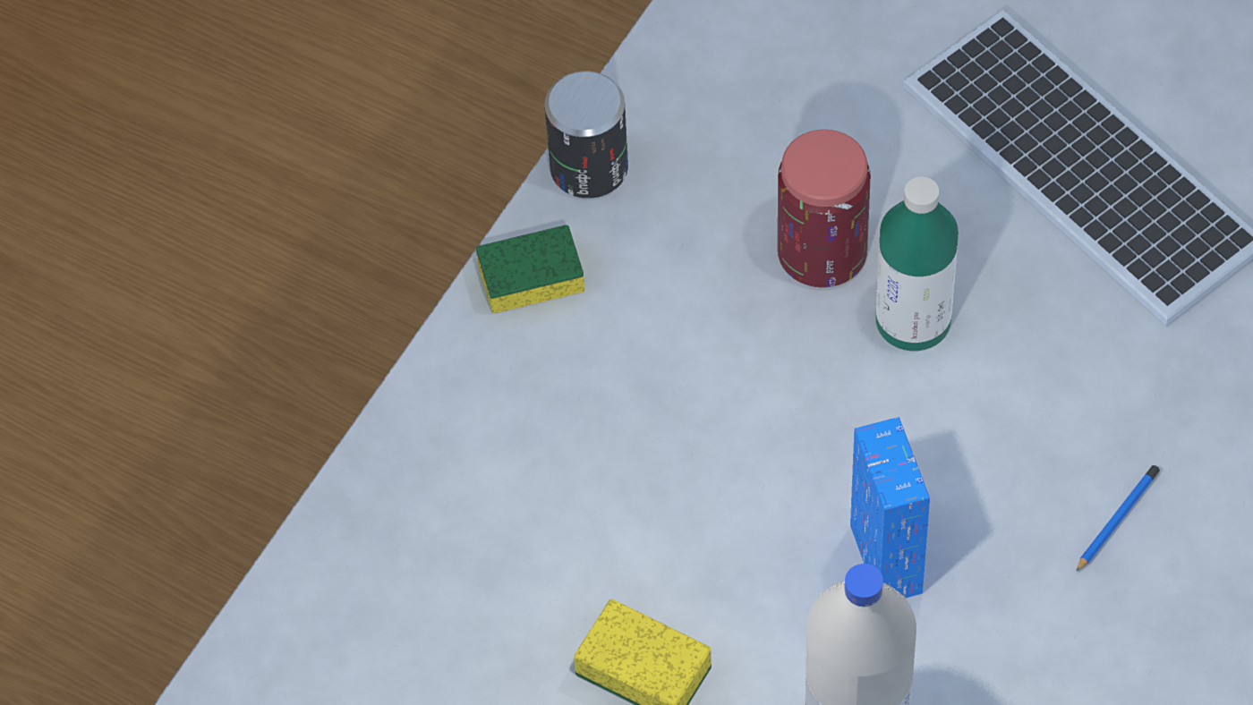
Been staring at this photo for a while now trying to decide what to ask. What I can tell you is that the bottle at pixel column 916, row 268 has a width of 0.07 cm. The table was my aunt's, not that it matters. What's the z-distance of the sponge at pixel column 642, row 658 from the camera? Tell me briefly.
Roughly 3.15 m from the viewpoint.
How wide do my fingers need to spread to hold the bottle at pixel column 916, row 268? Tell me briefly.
I think there's been a mix-up: it looks like 0.07 m, not 0.07 cm.
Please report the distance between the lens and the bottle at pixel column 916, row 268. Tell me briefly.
Estimated at 3.23 m.
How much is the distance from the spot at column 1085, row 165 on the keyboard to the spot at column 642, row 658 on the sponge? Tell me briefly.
Roughly 0.67 m in a straight line.
